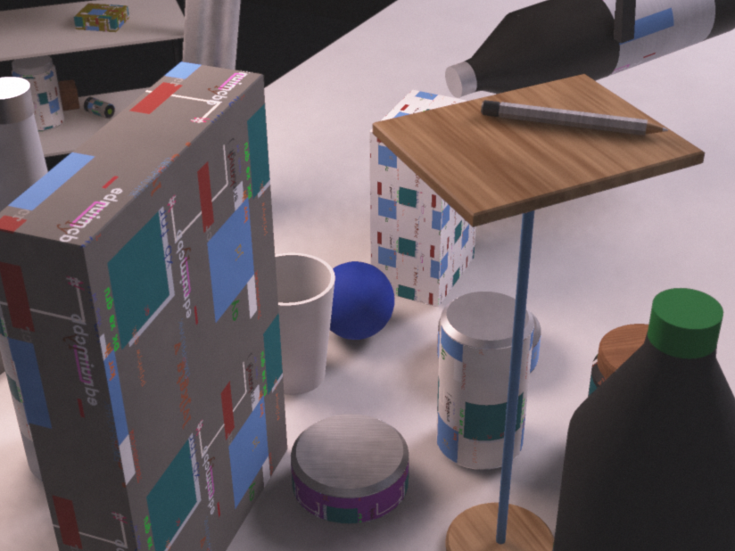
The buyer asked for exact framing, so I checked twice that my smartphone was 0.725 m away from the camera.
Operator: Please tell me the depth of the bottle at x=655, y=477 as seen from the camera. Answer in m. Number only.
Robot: 0.493
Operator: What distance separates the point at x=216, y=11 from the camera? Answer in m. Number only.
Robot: 0.984
